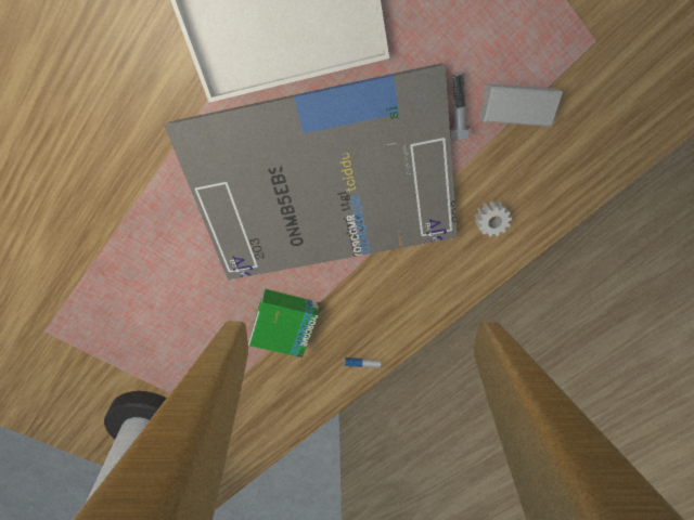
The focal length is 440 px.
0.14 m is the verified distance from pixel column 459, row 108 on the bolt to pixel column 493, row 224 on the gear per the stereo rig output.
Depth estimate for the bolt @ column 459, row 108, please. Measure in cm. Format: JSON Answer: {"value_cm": 41}
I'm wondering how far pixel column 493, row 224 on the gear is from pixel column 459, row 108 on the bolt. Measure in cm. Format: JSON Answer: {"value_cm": 14}
